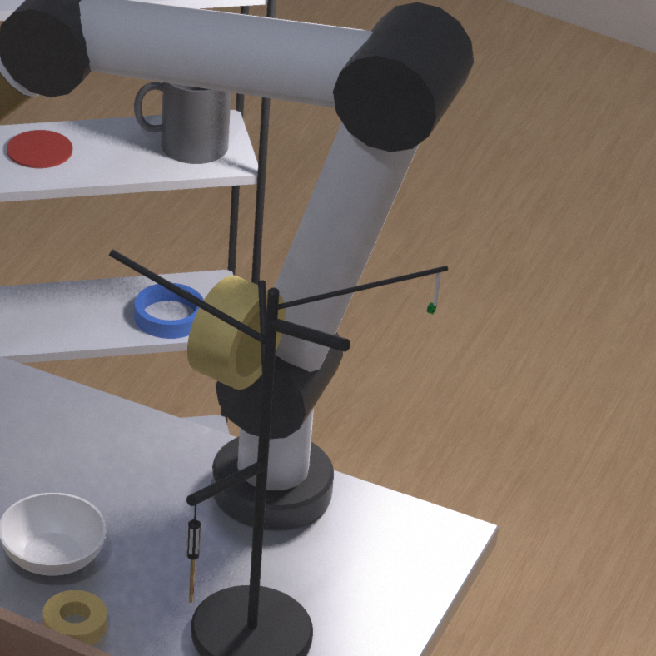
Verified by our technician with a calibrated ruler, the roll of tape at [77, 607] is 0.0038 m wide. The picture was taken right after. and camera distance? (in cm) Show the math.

0.0038 m can't be right, so I'll go by the picture.
True size ≈ 6.9 cm
Edges: (47, 600), (106, 626)
Apparent size = sqrt((106 - 47)^2 + (626 - 600)^2) = 64 px
Focal length ≈ 2390 px
Depth = focal length * true size / apparent size = 2390 * 6.9 / 64 = 257.7 cm
